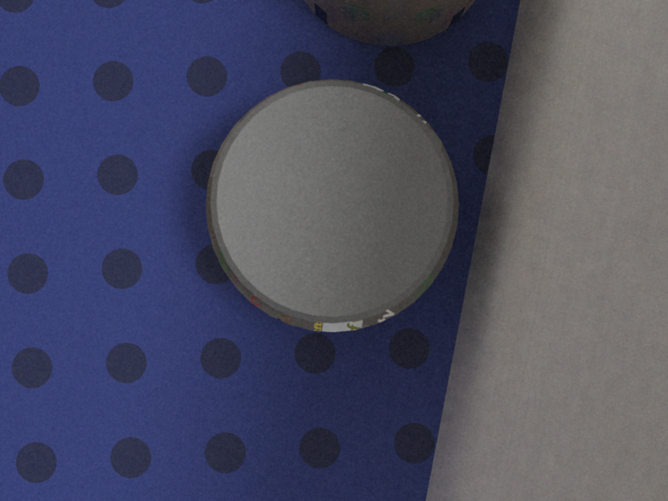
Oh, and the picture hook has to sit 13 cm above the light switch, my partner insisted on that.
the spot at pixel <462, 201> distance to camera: 50 cm.
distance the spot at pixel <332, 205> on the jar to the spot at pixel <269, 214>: 1.9 cm.
